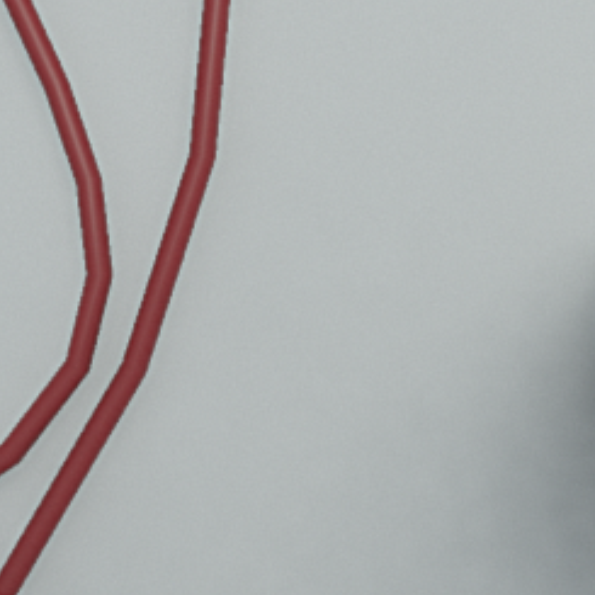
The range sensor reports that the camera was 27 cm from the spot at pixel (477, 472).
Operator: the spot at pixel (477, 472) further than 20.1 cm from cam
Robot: Yes
